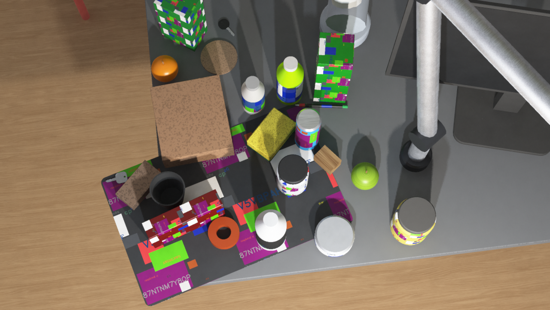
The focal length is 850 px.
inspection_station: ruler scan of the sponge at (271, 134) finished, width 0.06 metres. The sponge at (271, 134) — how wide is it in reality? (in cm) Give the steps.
Actual span ≈ 6.0 cm (your figure)
There's nothing to calculate: the width is 6.0 cm.
